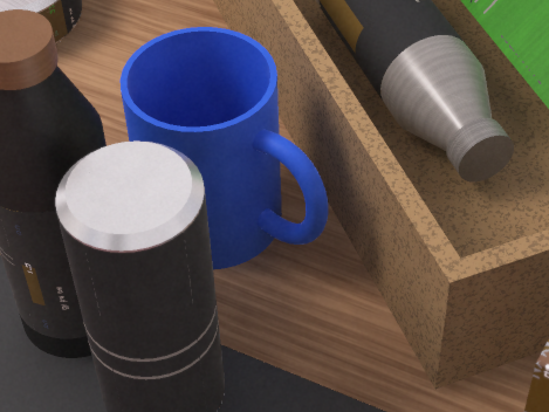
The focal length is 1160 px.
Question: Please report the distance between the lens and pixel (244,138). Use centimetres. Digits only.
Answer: 50

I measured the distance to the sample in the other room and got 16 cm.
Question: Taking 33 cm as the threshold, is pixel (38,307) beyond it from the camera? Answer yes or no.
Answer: Yes

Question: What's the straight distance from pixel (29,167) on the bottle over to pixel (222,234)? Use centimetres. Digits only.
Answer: 13

